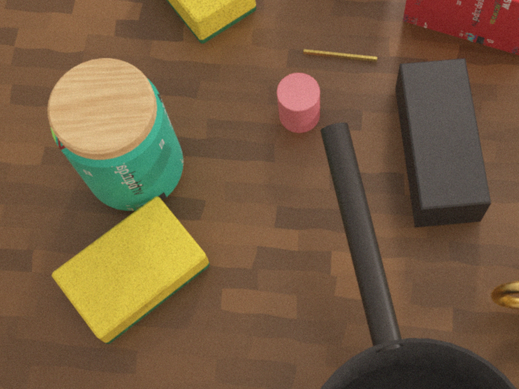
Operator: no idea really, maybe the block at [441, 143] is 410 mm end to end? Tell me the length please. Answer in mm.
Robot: 143
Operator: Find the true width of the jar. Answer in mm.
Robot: 84
